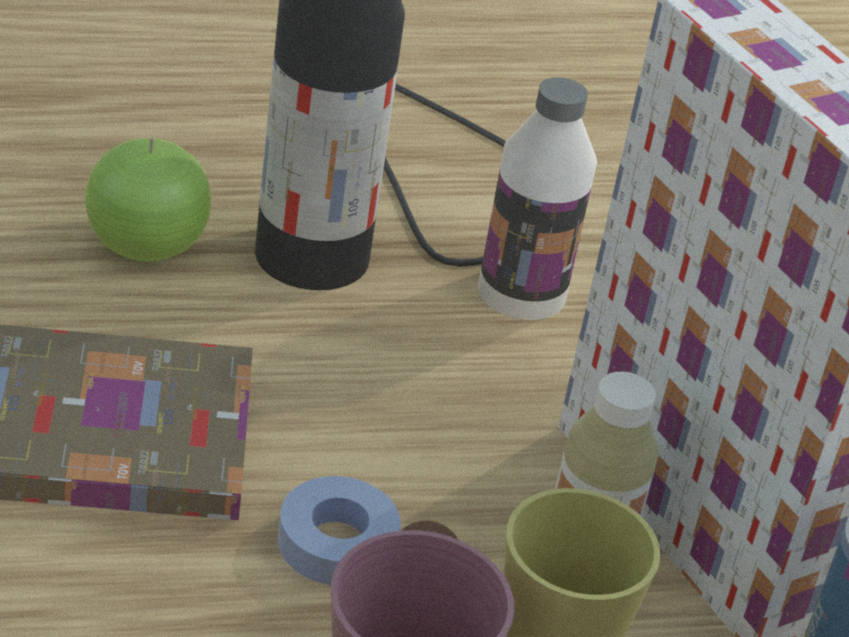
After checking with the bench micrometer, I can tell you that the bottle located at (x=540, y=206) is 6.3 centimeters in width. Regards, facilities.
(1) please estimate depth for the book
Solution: 127 centimeters.
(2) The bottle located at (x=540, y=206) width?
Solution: 6.3 centimeters.
